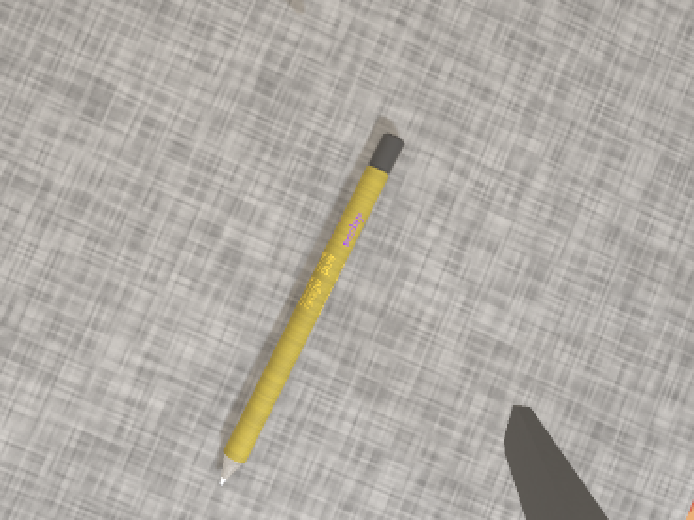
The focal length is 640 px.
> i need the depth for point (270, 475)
The camera is 241 millimeters from point (270, 475).
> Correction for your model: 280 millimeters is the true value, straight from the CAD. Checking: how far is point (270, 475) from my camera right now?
Based on your figure, 280 millimeters.
